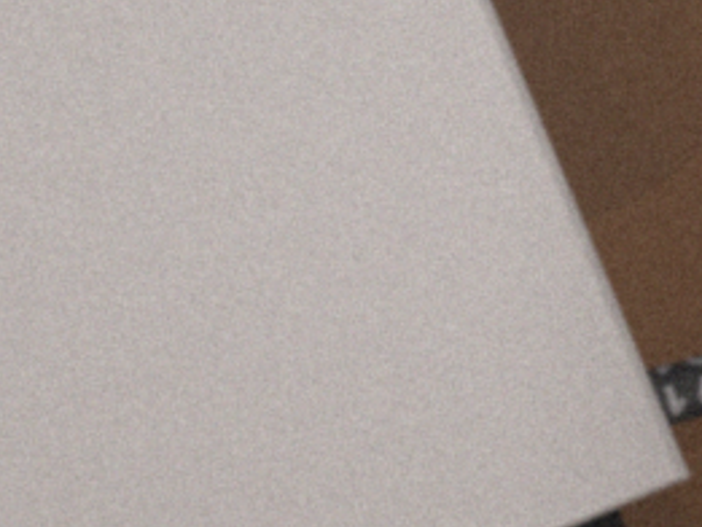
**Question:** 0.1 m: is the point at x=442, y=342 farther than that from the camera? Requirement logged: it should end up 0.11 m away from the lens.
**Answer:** No

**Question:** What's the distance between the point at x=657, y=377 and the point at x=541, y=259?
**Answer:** Close to 0.09 m.

